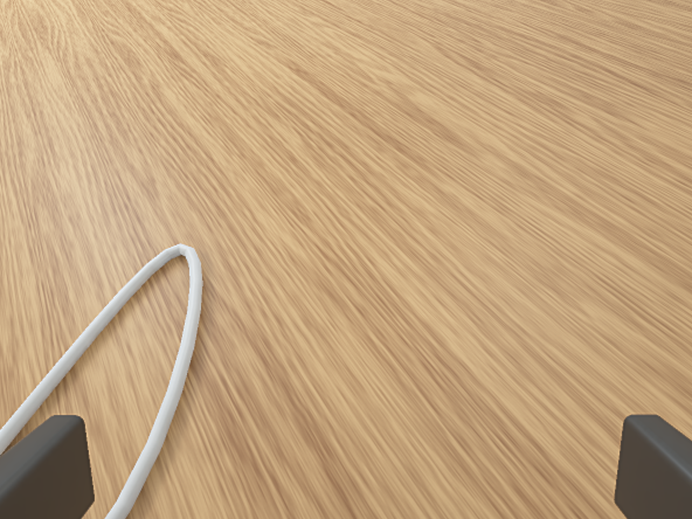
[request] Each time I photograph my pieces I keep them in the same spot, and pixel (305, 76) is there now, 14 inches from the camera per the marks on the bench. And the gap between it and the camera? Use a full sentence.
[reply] Seen from the camera, pixel (305, 76) lies at a depth of 14 inches.
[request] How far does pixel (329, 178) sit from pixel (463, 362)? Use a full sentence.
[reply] As the crow flies, pixel (463, 362) to pixel (329, 178) is 5 inches.
